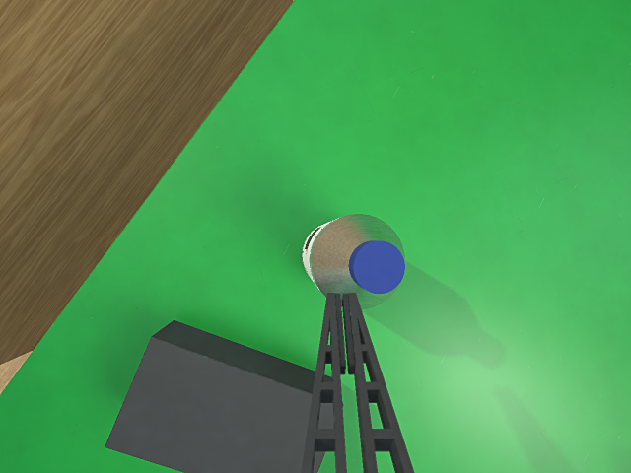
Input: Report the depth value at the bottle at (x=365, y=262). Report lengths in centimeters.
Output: It's about 17.8 cm away.
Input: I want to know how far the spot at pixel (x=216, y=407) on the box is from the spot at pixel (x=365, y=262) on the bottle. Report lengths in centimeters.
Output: The distance is about 19.1 cm.
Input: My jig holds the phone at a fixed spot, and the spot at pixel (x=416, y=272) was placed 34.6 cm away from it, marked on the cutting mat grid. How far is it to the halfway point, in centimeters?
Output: Going by the figure you gave, it's 17.3 cm.
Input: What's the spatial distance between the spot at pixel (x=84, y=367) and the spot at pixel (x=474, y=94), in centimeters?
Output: I get 49.8 cm.
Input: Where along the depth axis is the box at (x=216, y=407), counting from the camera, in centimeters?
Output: The depth is 26.6 cm.
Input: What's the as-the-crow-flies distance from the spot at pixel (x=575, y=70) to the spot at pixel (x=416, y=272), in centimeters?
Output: I get 30.3 cm.
